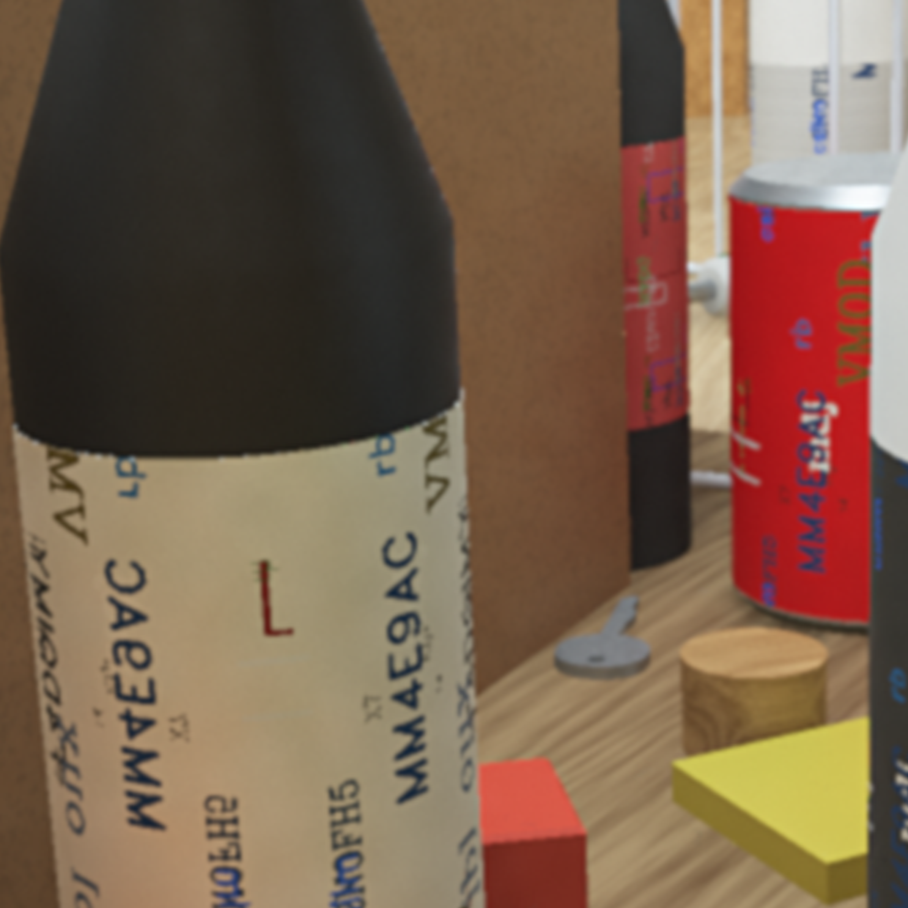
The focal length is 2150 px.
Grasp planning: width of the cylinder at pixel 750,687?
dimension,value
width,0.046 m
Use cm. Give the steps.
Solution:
Actual size = 4.6 cm (as stated)
Answer: 4.6 cm
